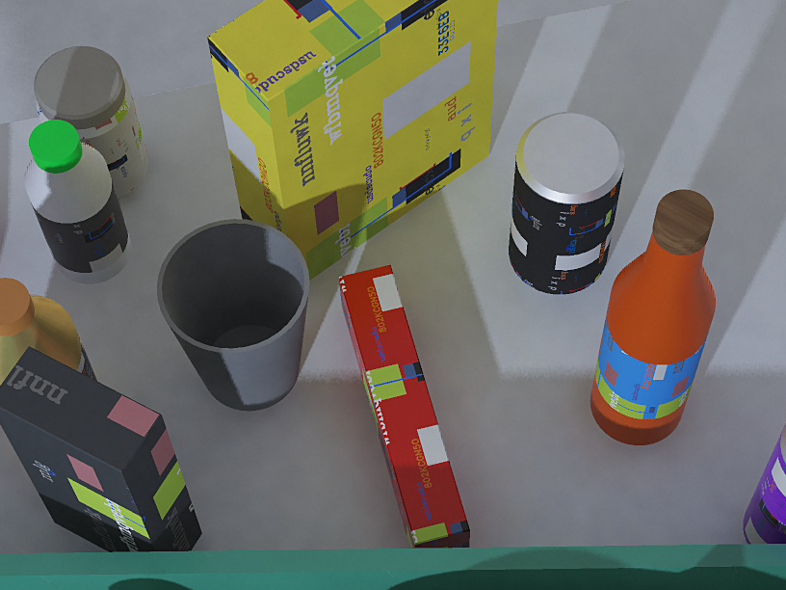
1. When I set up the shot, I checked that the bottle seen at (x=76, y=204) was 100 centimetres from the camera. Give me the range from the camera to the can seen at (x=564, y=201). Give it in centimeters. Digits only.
97.2
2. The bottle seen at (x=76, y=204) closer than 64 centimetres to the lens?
nope
